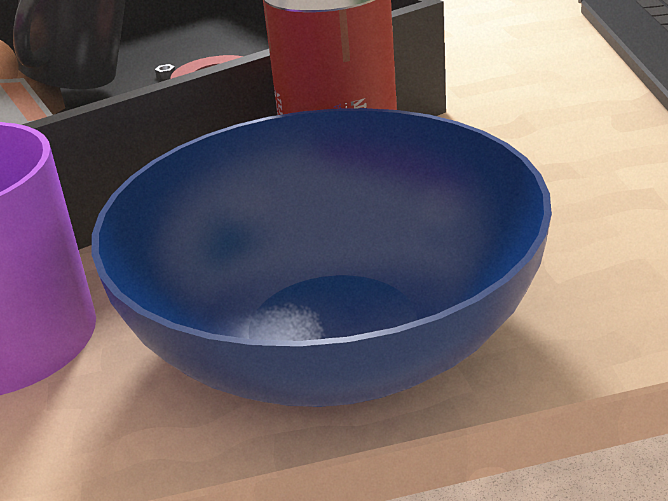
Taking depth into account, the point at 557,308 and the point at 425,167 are 9.6 cm apart.
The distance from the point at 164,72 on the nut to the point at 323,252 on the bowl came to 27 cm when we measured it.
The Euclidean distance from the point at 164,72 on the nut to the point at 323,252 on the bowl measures 27 cm.
